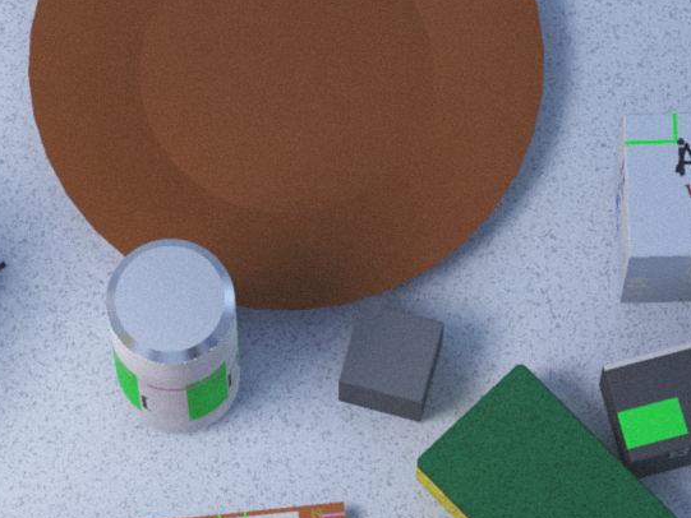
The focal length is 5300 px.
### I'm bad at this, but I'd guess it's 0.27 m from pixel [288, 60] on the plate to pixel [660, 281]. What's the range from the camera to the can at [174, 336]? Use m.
It's about 2.17 m away.

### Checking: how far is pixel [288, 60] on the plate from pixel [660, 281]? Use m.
I get 0.2 m.

